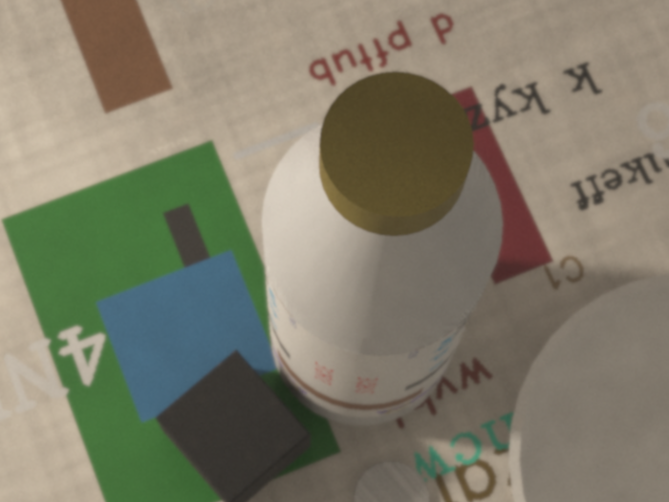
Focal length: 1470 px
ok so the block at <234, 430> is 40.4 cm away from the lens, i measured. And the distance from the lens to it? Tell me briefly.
40.4 cm.

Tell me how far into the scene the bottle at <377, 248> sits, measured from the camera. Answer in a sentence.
That's 29.6 cm.

